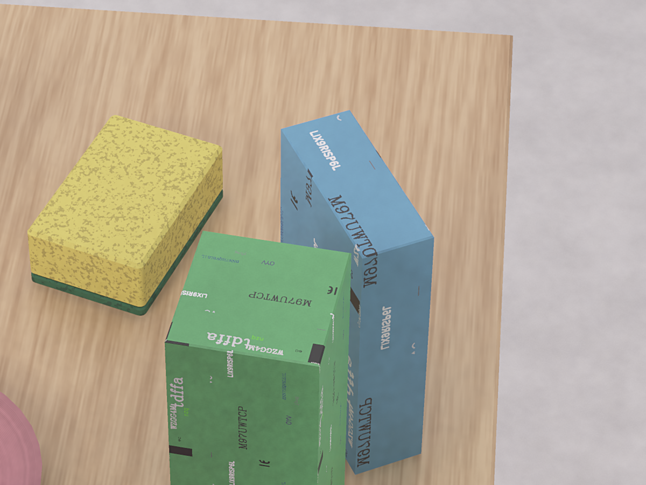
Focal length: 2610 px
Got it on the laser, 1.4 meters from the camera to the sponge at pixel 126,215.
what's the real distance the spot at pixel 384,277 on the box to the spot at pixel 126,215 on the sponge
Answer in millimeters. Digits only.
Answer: 220
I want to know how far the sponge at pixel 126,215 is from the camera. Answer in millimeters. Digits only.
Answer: 1400
